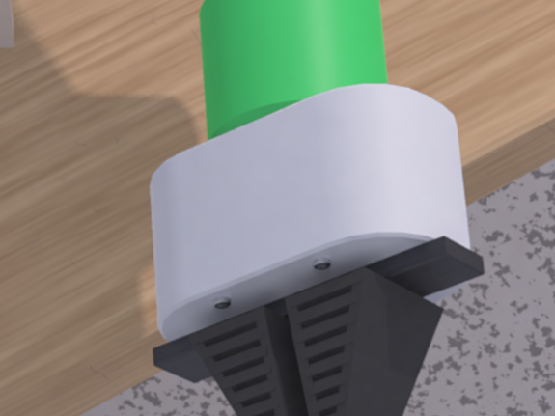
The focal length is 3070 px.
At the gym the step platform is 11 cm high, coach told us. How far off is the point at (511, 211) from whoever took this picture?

About 195.3 cm

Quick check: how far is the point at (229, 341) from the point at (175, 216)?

About 4 cm

